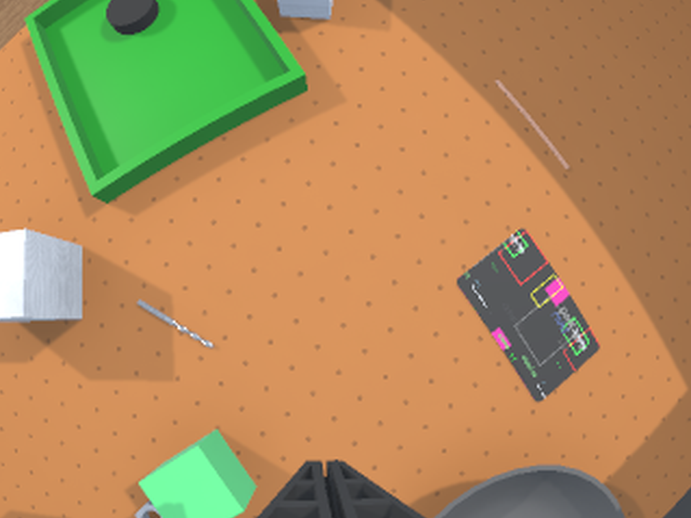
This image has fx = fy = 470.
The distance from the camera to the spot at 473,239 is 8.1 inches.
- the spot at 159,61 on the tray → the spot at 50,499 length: 9.1 inches
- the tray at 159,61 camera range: 8.4 inches
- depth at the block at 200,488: 6.2 inches
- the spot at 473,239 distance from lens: 8.1 inches
